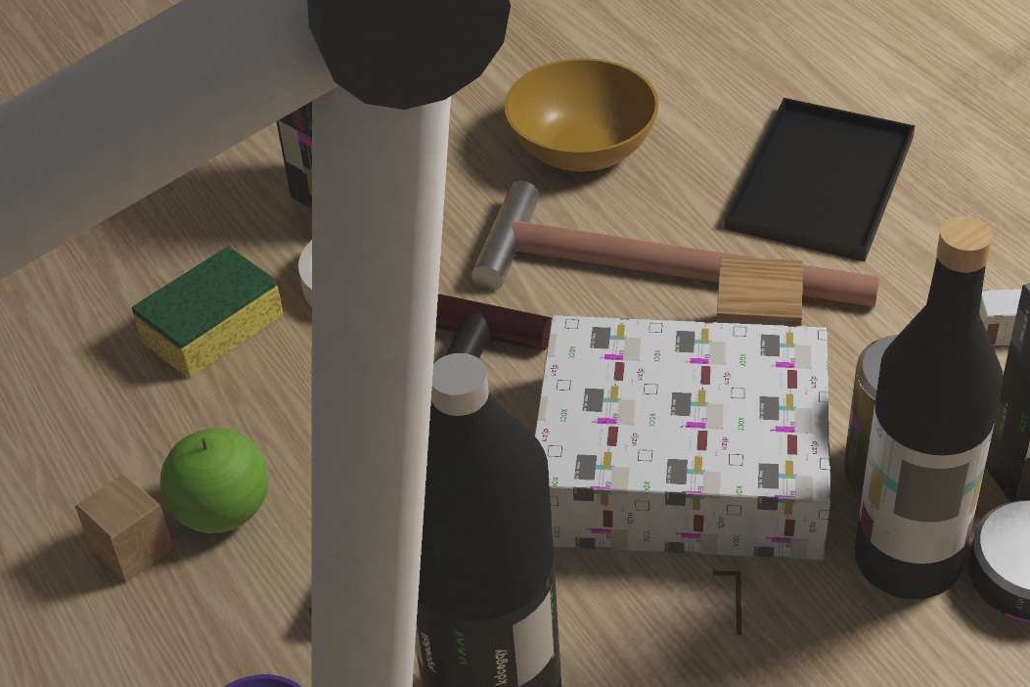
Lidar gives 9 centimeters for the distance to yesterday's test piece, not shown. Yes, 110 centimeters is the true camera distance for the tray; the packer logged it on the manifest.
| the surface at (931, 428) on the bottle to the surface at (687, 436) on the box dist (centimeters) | 15 |
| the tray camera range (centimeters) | 110 |
